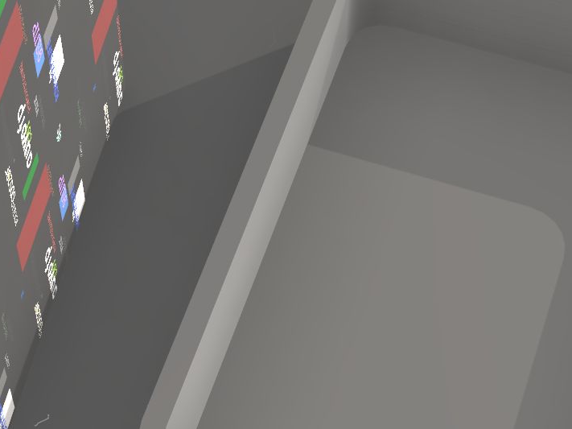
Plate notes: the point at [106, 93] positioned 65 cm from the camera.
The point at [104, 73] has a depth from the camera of 64 cm.
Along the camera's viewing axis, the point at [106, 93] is 65 cm out.
